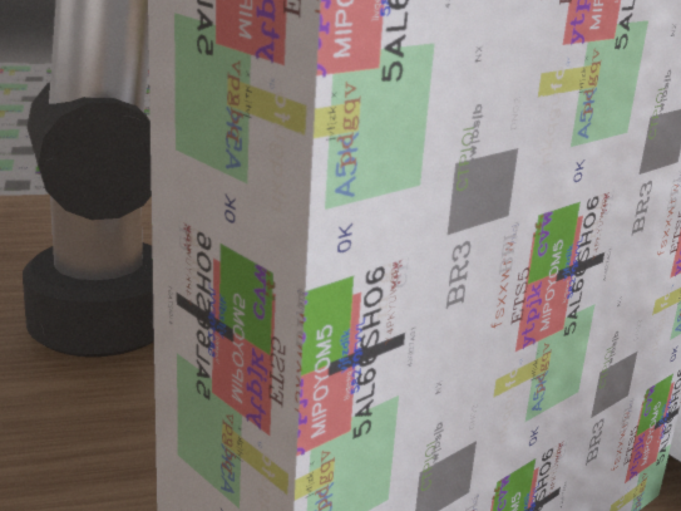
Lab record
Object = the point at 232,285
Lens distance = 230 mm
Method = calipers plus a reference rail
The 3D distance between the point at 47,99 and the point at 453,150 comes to 312 mm.
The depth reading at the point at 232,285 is 230 mm.
